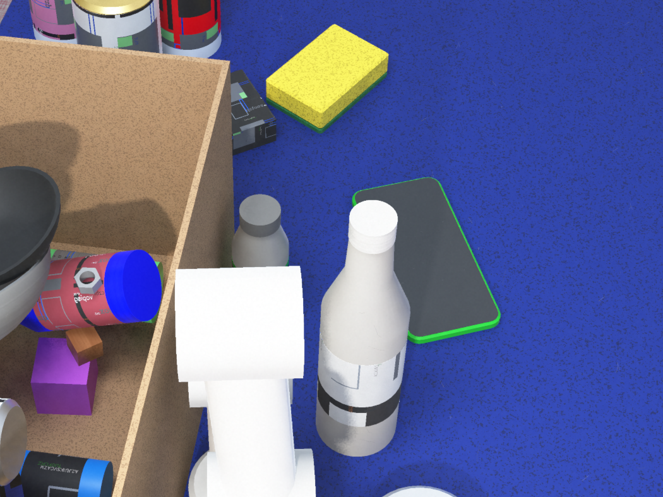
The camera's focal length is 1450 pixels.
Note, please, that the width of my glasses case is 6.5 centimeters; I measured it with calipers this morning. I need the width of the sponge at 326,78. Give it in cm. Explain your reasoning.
Distance from the camera ≈ 128.6 cm
Endpoints: (302, 50), (352, 106)
Size in the image = √((352 - 302)² + (106 - 50)²) = 75 px
True size = distance from the camera · size in the image / focal length = 128.6 · 75 / 1450 = 6.7 cm
